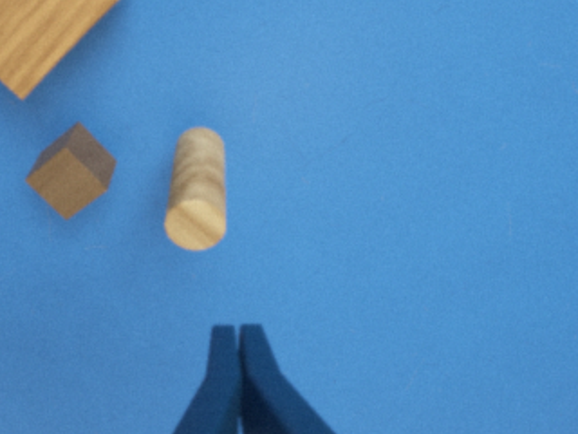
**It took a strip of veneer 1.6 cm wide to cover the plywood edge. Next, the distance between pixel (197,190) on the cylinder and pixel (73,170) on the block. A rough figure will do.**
About 6 cm apart.

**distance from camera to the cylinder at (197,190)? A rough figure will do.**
19 cm or so.

